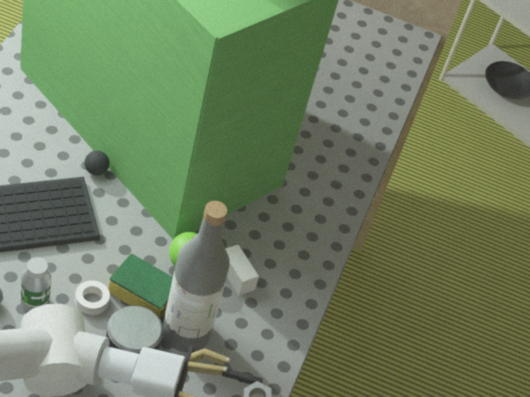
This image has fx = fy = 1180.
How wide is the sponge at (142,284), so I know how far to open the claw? 0.3 feet.
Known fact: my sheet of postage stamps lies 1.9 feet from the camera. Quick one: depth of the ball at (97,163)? 6.5 feet.
